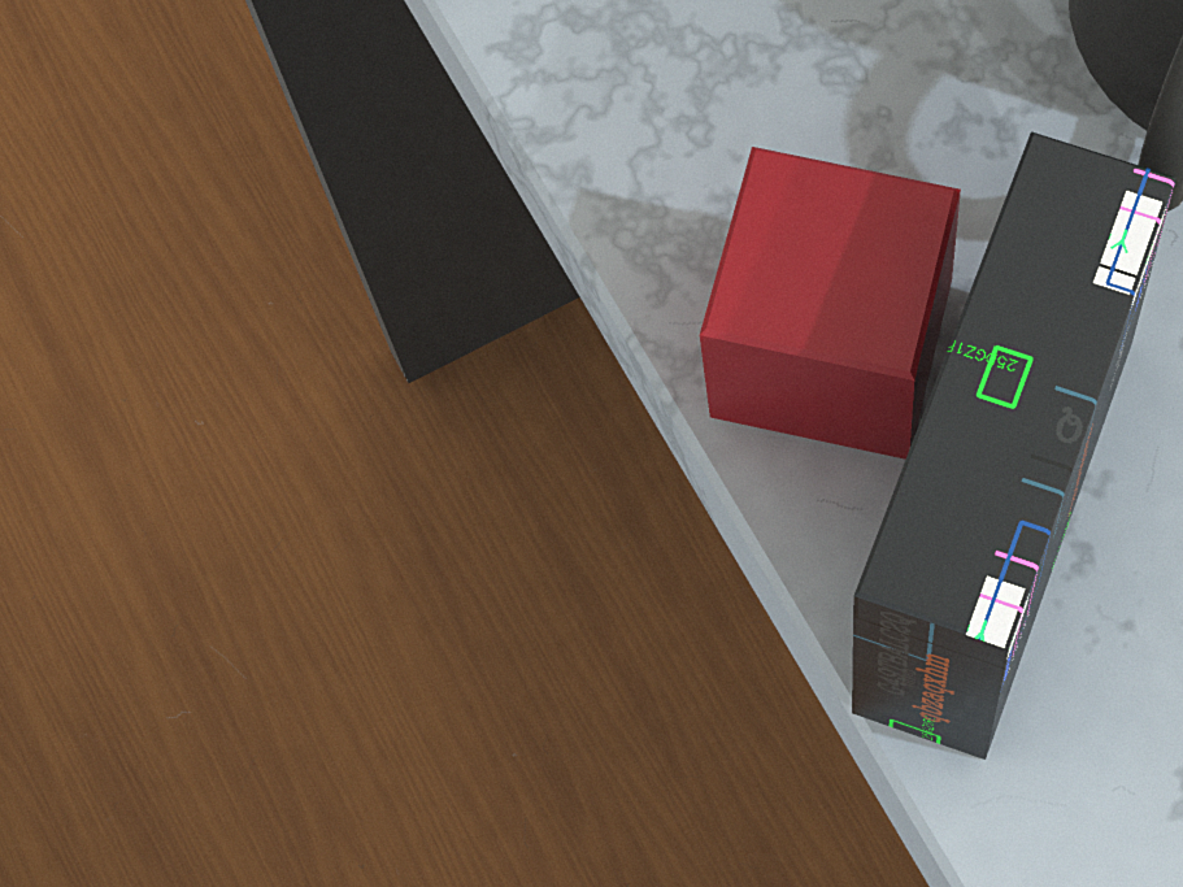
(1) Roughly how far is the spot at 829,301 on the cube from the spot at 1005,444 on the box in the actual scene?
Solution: 6.1 cm
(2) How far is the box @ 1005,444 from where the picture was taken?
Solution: 42 cm
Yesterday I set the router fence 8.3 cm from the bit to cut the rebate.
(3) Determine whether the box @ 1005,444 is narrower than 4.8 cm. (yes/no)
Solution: yes
